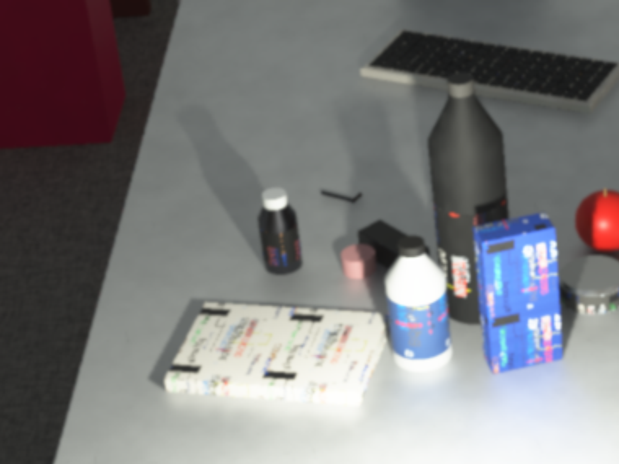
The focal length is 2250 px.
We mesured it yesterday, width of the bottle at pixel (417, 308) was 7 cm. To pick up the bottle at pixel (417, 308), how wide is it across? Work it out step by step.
Actual span = 7.0 cm (as stated)
There's nothing to calculate: the width is 7.0 cm.
